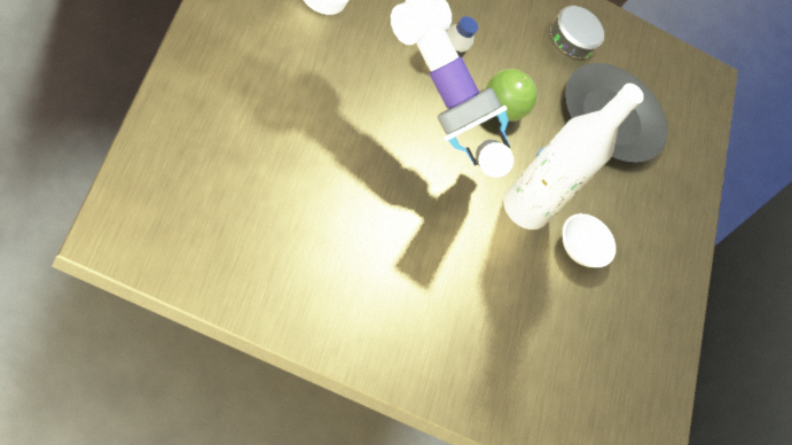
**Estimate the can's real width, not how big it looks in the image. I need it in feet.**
0.3

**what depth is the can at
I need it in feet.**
7.7

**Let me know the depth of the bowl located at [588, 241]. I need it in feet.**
7.1

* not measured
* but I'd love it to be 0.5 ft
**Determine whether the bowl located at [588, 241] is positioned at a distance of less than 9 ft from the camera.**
yes

